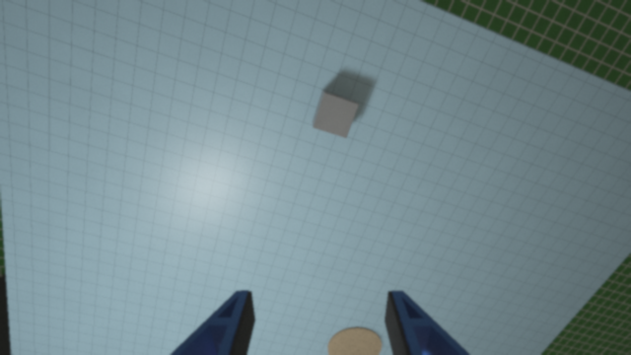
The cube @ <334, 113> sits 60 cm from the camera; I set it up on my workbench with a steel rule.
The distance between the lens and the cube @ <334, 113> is 60 cm.
